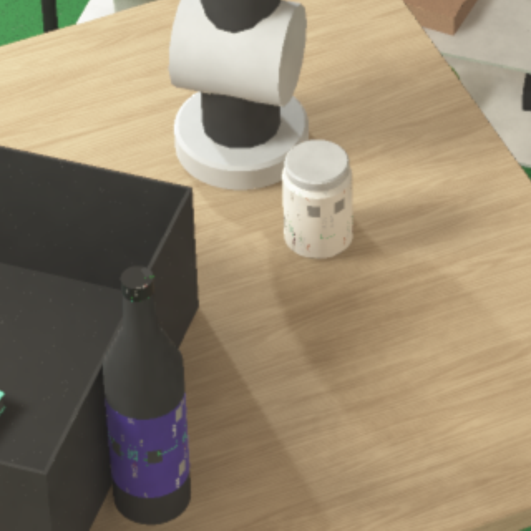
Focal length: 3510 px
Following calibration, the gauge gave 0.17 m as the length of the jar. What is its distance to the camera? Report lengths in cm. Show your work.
Actual size = 17.0 cm (given)
Endpoints: (315, 140), (319, 257)
Apparent size = sqrt((319 - 315)^2 + (257 - 140)^2) = 117 px
Depth = focal length * actual size / apparent size = 3510 * 17.0 / 117 = 510.0 cm
